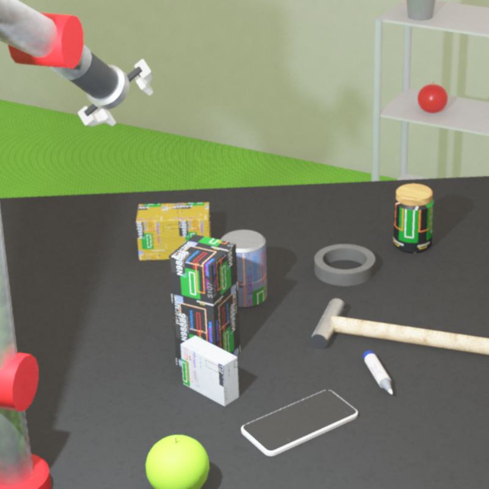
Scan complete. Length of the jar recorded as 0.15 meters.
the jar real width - 0.08 meters
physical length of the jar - 0.15 meters
